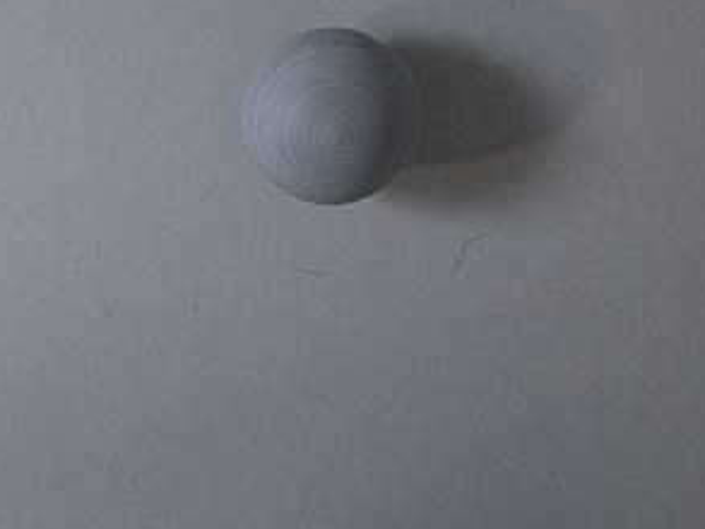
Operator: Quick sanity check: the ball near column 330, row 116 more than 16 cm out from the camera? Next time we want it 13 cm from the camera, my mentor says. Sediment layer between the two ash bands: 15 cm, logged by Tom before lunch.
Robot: Yep.
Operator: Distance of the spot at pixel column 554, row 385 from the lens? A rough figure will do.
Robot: ~32 cm.
